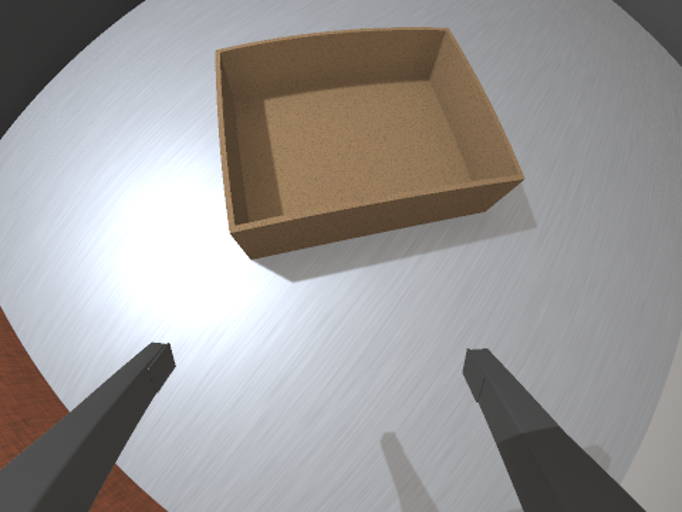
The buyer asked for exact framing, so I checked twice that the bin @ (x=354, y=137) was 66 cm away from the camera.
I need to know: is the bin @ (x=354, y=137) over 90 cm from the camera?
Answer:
no
